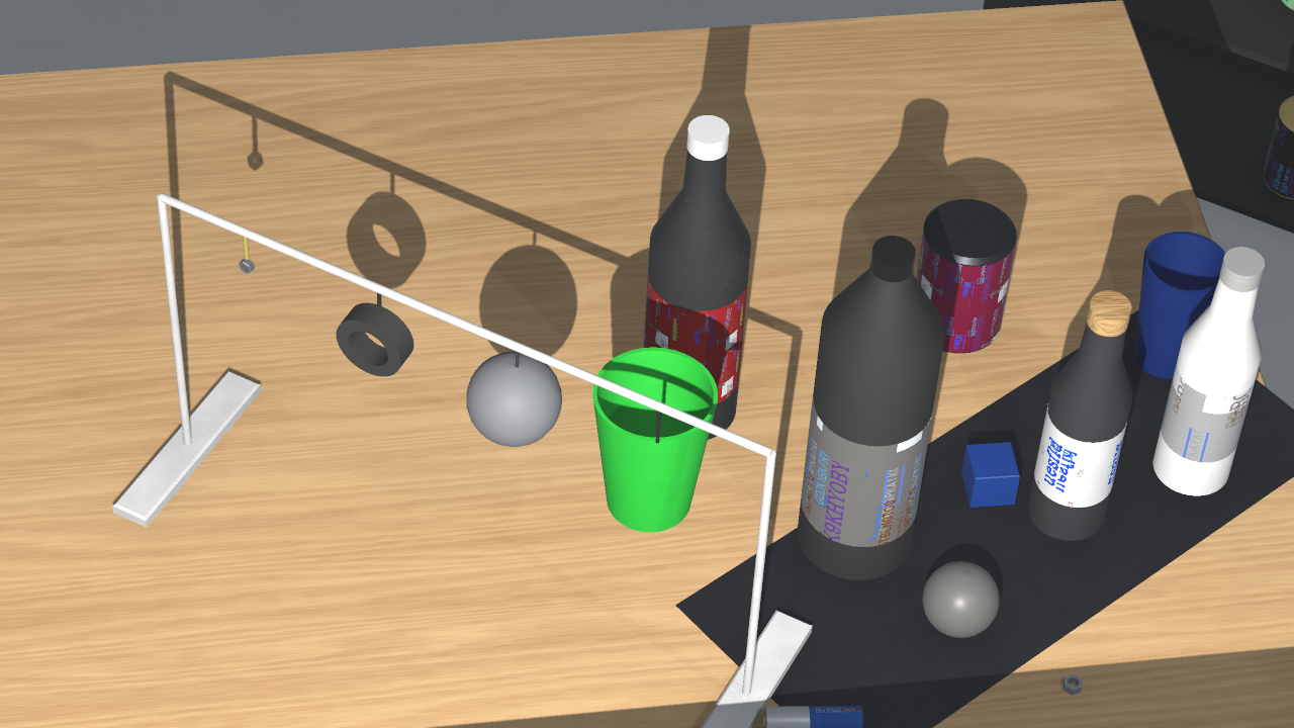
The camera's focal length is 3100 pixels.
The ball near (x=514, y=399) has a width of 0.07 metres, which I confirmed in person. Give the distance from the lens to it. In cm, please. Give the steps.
True span ~ 7.0 cm, as given
Endpoints: (469, 382), (557, 418)
Apparent span = sqrt((557 - 469)**2 + (418 - 382)**2) = 95 px
Distance from the camera = focal length * true span / apparent span = 3100 * 7.0 / 95 = 228.4 cm
